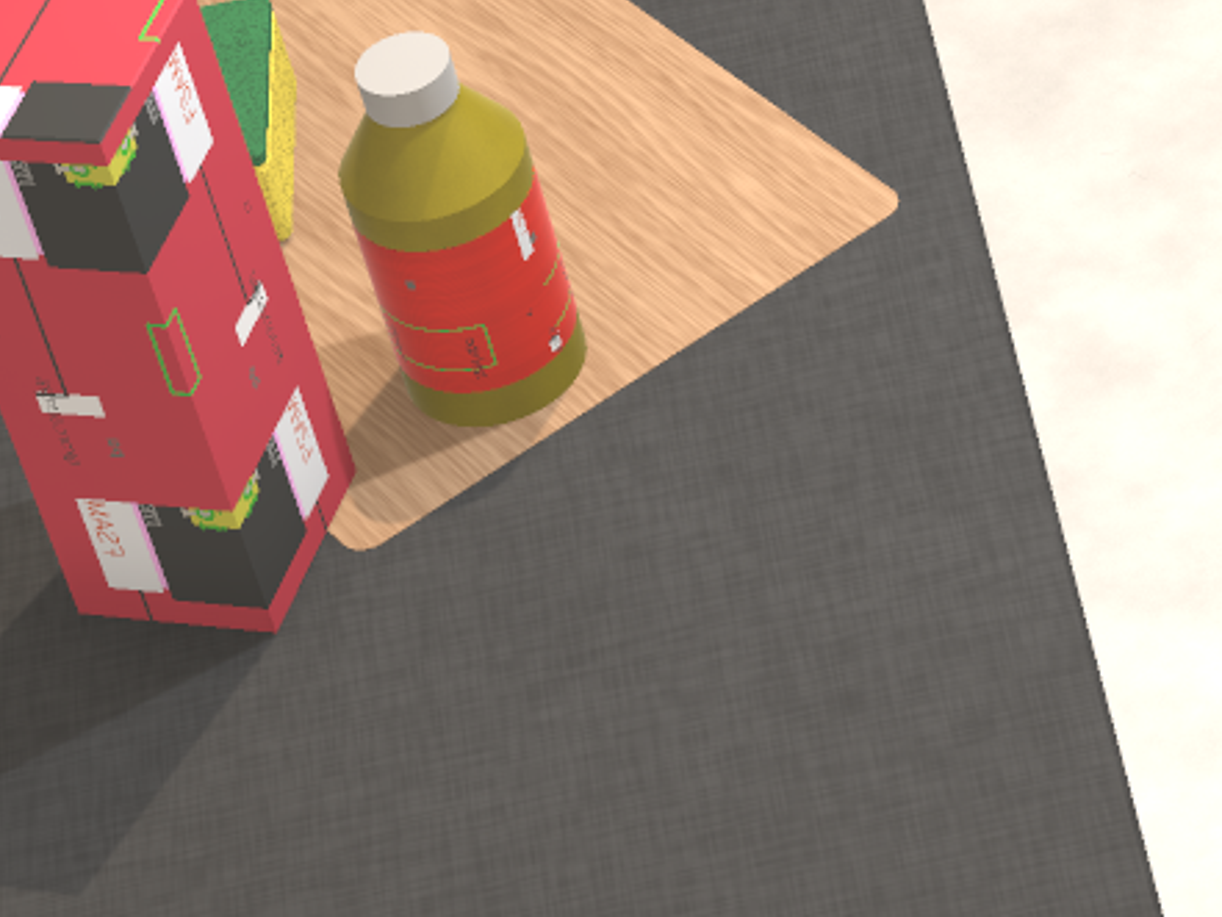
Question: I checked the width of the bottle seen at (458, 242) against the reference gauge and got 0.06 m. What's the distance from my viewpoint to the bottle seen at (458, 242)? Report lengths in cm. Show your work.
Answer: True size ~ 6.0 cm (as stated)
Edge pixels: (363, 257), (542, 199)
Size in the image = sqrt((542 - 363)**2 + (257 - 199)**2) = 188 px
Focal length ~ 5610 px
Distance = focal length * true size / size in the image = 5610 * 6.0 / 188 = 179.0 cm
